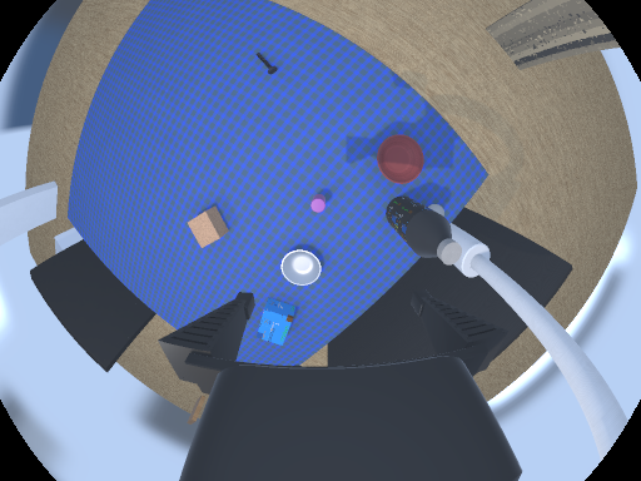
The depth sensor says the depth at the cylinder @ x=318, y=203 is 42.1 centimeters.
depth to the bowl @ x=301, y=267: 53.2 centimeters.
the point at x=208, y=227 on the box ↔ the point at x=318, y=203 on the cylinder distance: 25.1 centimeters.
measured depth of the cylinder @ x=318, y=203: 42.1 centimeters.
